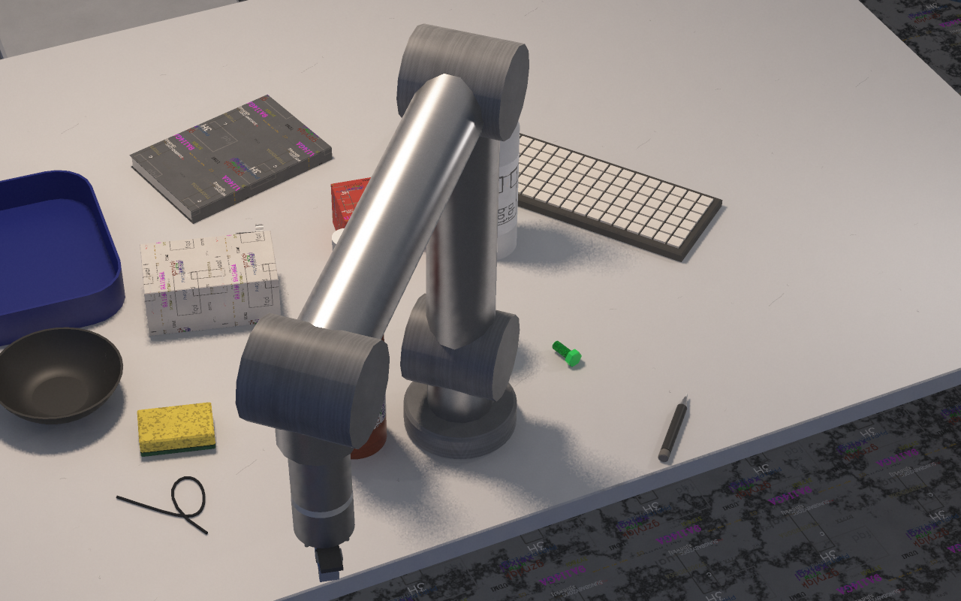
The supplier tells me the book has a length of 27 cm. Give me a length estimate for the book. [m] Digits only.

0.27

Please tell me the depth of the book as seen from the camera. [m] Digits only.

3.32

